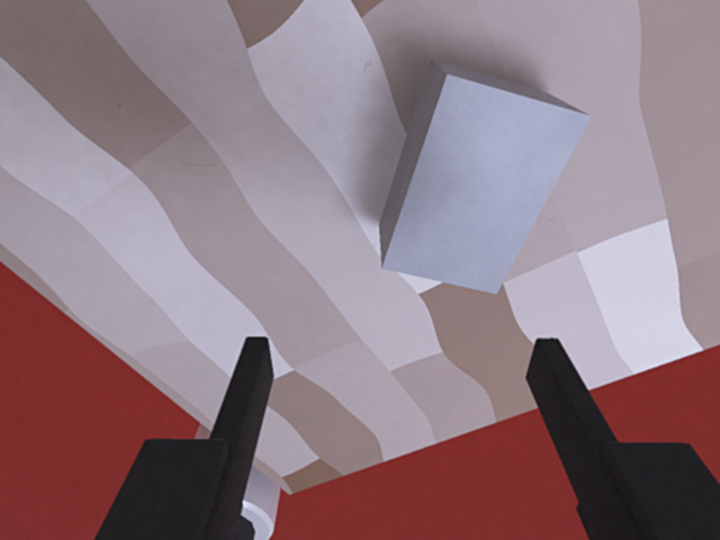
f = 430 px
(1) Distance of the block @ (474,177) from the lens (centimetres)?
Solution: 16.7
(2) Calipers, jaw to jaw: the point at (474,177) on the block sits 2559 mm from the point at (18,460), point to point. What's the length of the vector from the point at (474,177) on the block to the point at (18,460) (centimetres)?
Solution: 255.9
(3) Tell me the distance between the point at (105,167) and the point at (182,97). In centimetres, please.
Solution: 6
